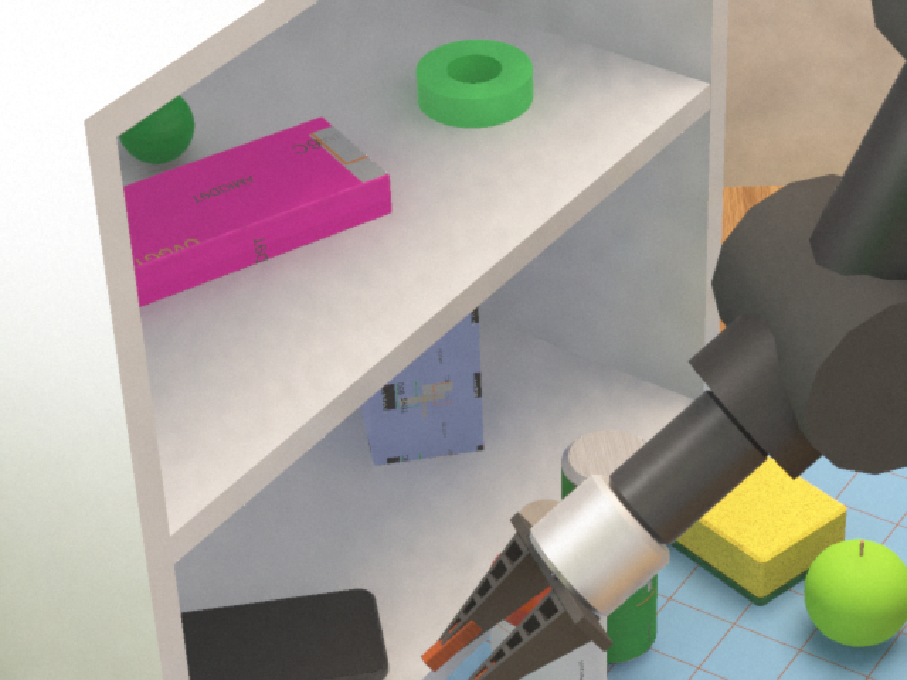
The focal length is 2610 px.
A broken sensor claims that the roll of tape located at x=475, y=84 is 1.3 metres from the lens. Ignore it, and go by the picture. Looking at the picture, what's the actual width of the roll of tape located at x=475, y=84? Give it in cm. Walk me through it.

Depth ≈ 147.8 cm
Opposite edges: (418, 86), (532, 81)
Span in pixels = √((532 - 418)² + (86 - 81)²) = 114 px
Real span = depth · span in pixels / focal length = 147.8 · 114 / 2610 = 6.5 cm
